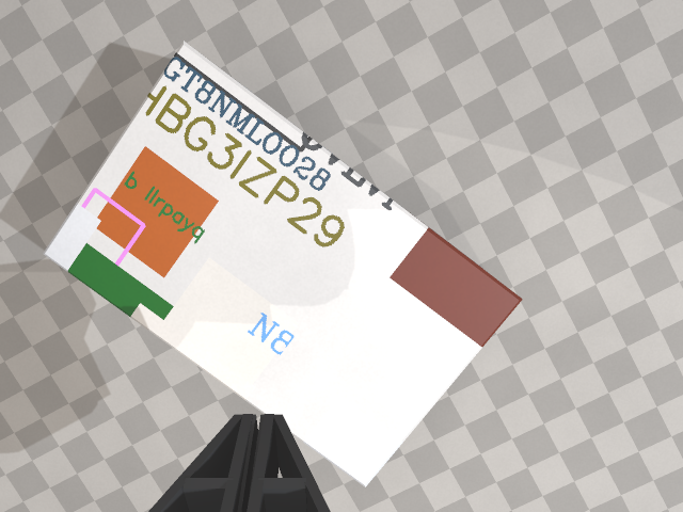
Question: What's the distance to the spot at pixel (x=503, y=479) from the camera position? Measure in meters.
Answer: Around 0.196 m.

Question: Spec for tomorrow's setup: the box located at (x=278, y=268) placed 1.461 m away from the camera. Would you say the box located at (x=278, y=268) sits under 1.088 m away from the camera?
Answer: Yes

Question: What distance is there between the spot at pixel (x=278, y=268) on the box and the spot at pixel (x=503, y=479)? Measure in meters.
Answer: It's about 0.121 m.

